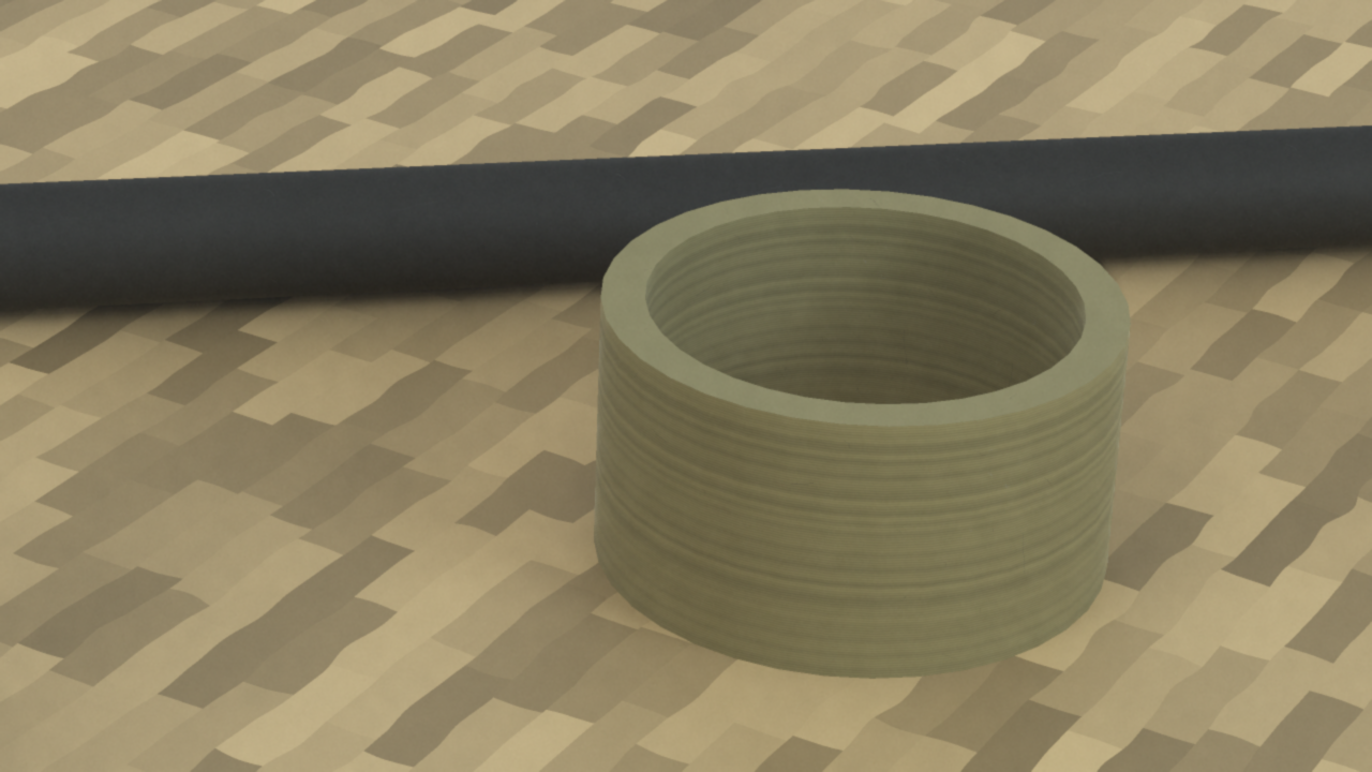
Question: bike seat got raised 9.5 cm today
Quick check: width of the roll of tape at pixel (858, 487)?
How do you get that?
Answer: Distance from the camera ≈ 68.6 cm
Edges: (597, 420), (1118, 446)
Apparent span = √((1118 − 597)² + (446 − 420)²) = 522 px
Focal length ≈ 4010 px
True span = distance from the camera × apparent span ÷ focal length = 68.6 × 522 ÷ 4010 = 8.9 cm
